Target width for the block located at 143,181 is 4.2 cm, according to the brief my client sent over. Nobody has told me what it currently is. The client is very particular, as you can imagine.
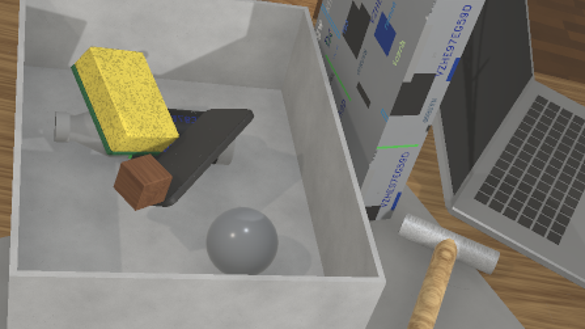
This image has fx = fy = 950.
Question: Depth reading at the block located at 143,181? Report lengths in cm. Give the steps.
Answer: True size ≈ 5.0 cm
Opposite edges: (123, 162), (162, 201)
Size in the image = √((162 - 123)² + (201 - 162)²) = 55 px
Depth = focal length × true size / size in the image = 950 × 5.0 / 55 = 86.4 cm
